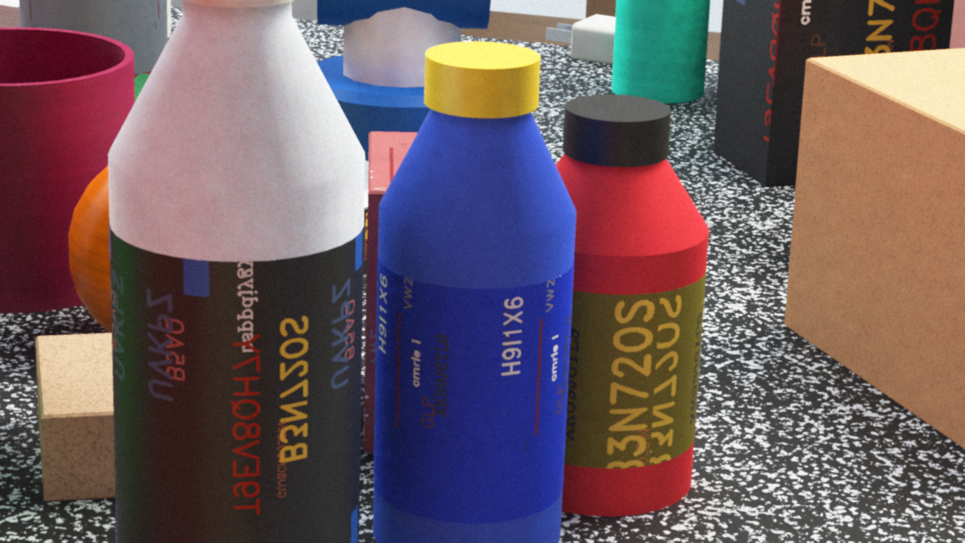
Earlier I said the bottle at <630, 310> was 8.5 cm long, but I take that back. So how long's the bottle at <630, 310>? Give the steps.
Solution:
Depth ≈ 63.7 cm
Edges: (630, 96), (637, 513)
Apparent span = √((637 - 630)² + (513 - 96)²) = 417 px
Focal length ≈ 2230 px
True span = depth × apparent span / focal length = 63.7 × 417 / 2230 = 11.9 cm
